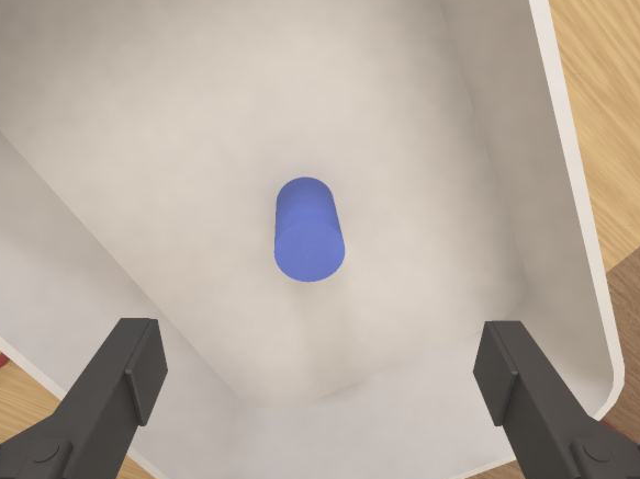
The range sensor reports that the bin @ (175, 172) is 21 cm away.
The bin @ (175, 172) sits 21 cm from the camera.
